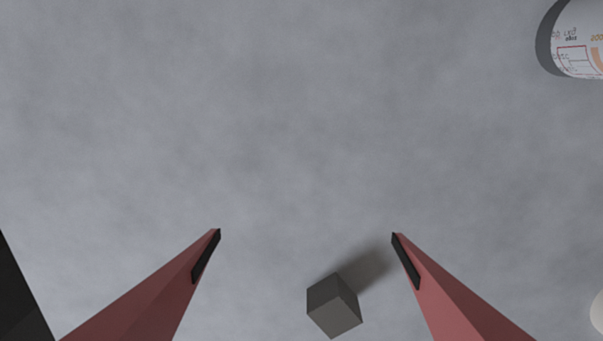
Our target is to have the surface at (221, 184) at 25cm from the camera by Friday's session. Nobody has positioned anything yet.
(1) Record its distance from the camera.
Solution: That's 26cm.
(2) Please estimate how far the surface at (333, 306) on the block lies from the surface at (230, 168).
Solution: Straight line: 15cm.
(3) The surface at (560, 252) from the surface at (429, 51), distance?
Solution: Around 23cm.
